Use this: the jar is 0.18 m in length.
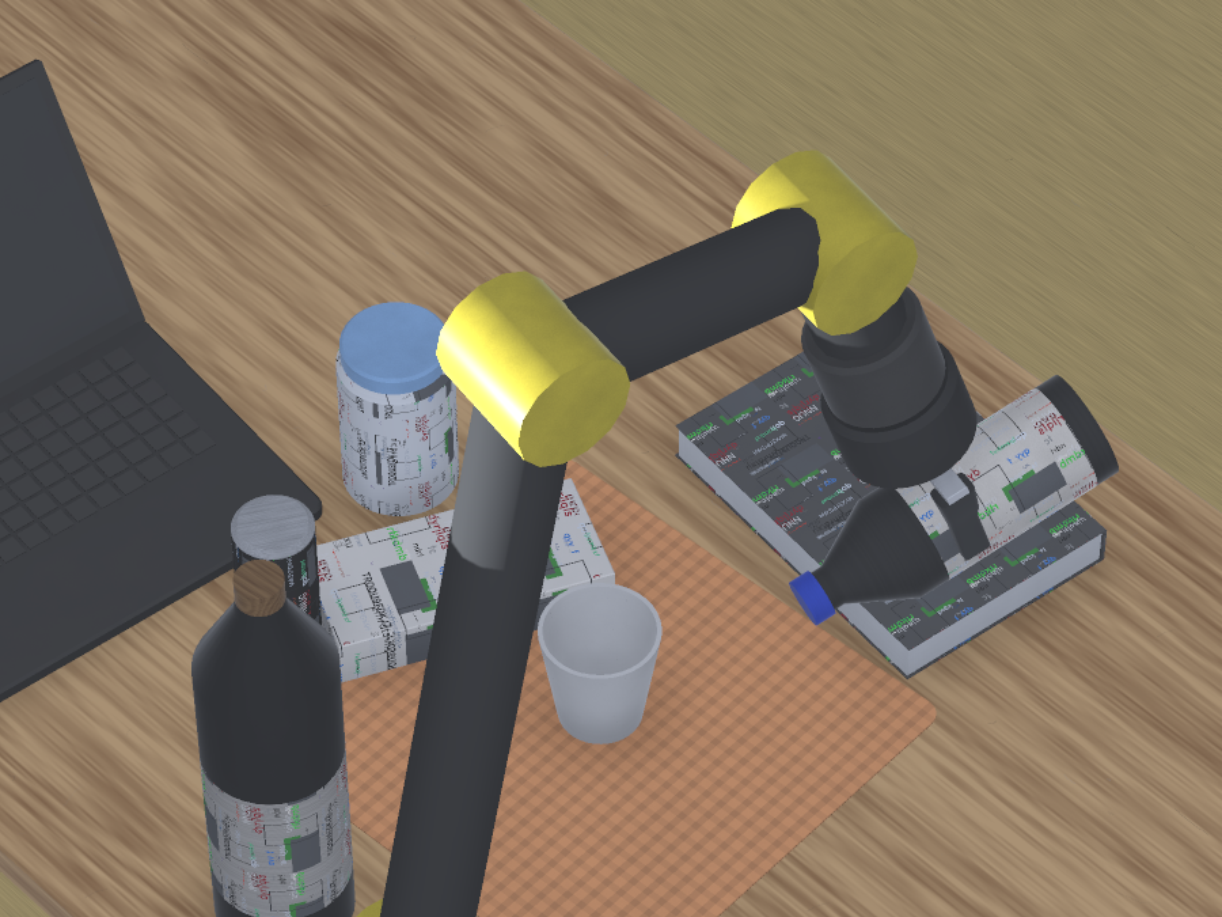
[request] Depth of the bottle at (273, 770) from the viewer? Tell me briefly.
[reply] 3.99 m.
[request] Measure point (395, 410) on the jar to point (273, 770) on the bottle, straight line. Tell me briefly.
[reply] 0.45 m
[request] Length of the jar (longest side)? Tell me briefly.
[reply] It's 0.18 m, as stated.
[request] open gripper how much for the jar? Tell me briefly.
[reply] 0.09 m wide.
